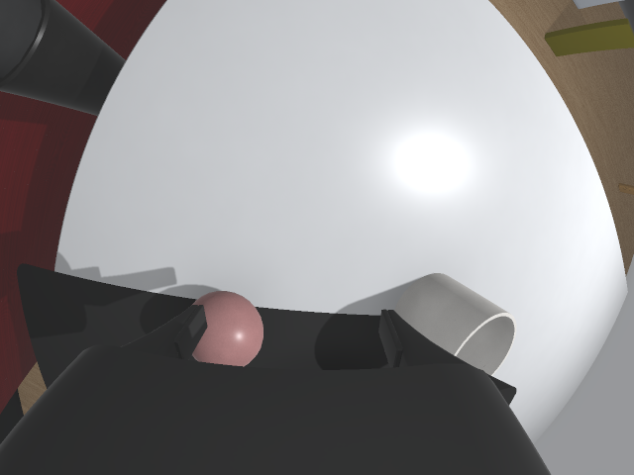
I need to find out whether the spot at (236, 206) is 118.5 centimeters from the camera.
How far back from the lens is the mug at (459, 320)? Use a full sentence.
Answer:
The depth of the mug at (459, 320) is 18.6 centimeters.
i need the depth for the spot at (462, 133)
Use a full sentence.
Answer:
The camera is separated from the spot at (462, 133) by 22.4 centimeters.
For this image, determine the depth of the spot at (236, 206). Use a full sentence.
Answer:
Relative to the camera, the spot at (236, 206) sits at a depth of 19.2 centimeters.
